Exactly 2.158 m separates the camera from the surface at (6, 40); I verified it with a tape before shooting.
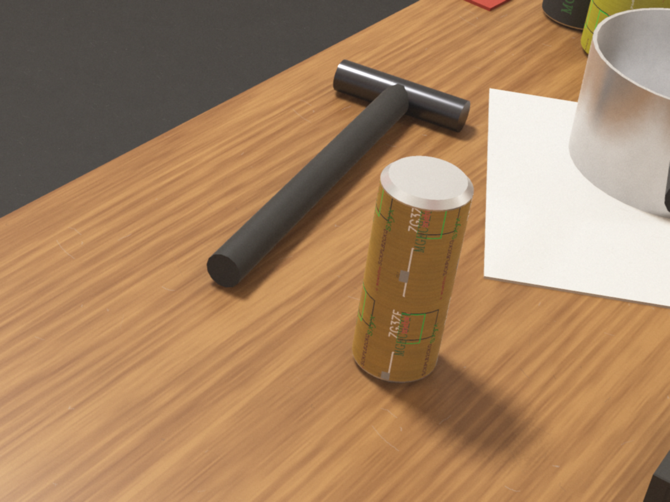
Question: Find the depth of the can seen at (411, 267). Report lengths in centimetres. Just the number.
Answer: 58.7

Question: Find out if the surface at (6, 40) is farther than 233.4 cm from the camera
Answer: No.

